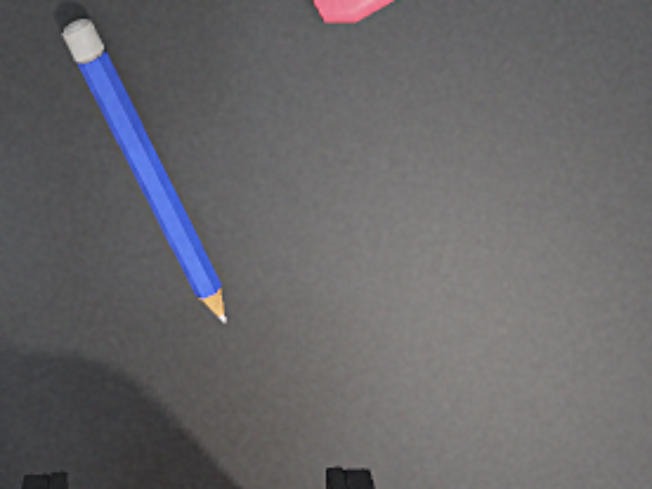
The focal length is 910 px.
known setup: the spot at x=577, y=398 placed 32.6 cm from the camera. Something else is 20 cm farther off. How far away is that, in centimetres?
52.6
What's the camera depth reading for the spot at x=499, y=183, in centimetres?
28.3
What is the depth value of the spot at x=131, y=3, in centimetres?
23.7
